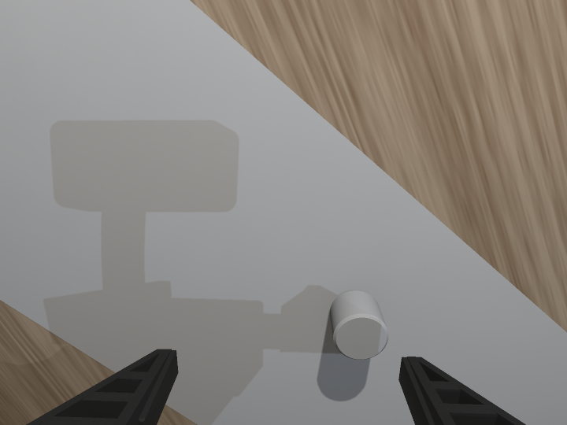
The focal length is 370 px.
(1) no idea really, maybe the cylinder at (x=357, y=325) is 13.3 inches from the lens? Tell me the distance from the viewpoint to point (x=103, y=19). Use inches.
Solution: About 6.9 inches.
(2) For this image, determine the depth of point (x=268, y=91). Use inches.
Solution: Maybe 7.2 inches.
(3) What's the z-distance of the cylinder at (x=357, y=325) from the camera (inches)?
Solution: 7.7 inches or so.
